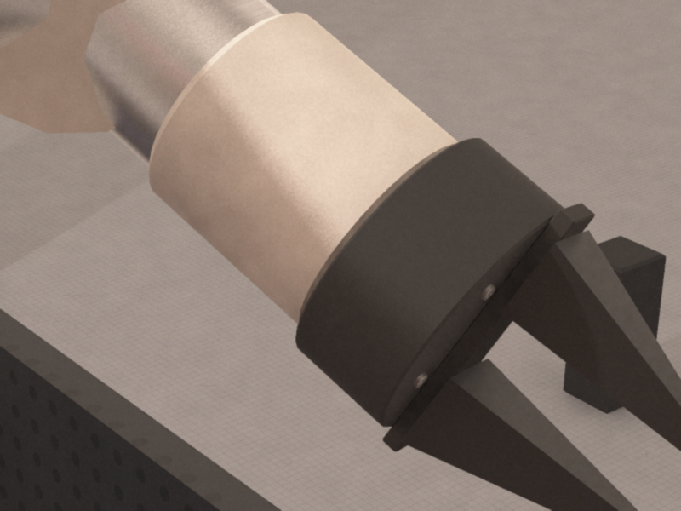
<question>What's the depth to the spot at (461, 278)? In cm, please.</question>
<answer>45.3 cm</answer>
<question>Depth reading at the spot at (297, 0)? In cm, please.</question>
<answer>410.9 cm</answer>
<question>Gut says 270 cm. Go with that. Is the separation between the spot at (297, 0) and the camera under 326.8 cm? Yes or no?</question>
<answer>No</answer>
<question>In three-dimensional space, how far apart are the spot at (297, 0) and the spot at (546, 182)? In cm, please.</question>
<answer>127.9 cm</answer>
